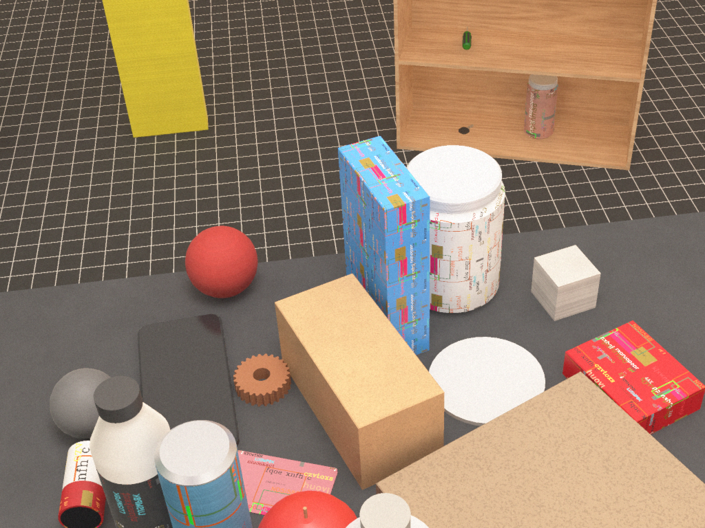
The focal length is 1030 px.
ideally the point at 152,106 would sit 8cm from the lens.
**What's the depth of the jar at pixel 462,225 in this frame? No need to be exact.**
86cm

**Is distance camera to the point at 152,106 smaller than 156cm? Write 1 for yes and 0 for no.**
0

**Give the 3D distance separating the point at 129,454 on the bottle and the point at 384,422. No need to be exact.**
19cm

